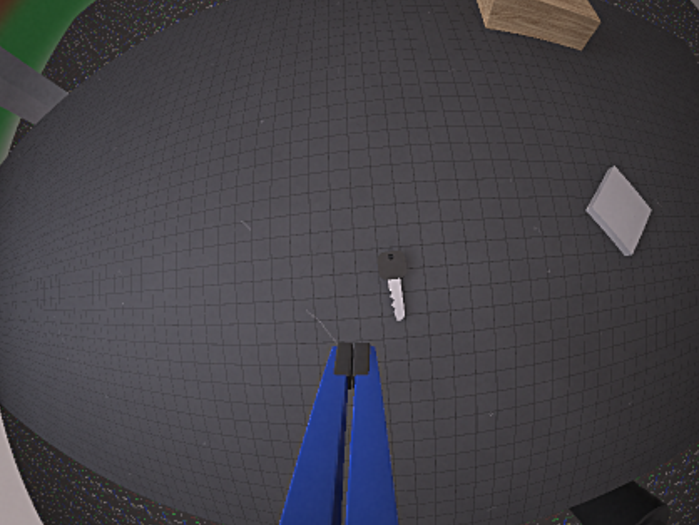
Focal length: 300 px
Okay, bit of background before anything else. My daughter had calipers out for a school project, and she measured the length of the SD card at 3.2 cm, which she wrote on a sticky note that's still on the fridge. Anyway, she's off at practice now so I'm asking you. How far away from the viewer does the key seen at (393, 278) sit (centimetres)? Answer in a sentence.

The distance between the lens and the key seen at (393, 278) is 19.8 cm.

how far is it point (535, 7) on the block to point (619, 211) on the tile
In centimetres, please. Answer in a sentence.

The segment joining point (535, 7) on the block and point (619, 211) on the tile has a length of 20.8 cm.

